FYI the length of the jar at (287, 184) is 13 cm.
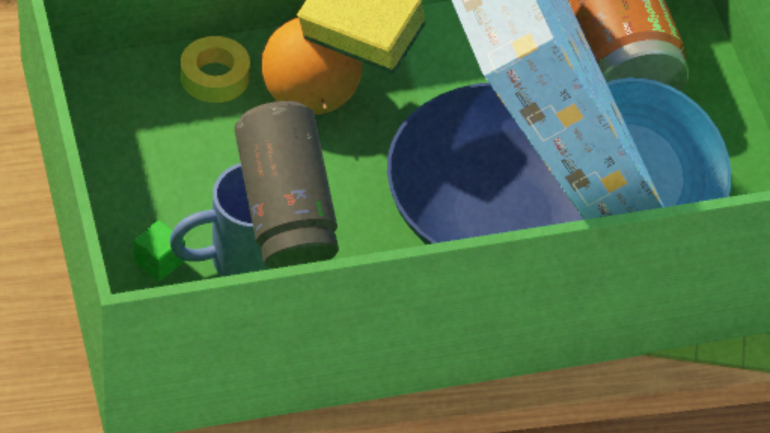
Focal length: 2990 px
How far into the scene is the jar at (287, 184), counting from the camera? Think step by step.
Actual size ~ 13.0 cm (as stated)
Endpoints: (270, 102), (302, 262)
Size in the image = sqrt((302 - 270)**2 + (262 - 102)**2) = 163 px
Distance = focal length * actual size / size in the image = 2990 * 13.0 / 163 = 238.5 cm
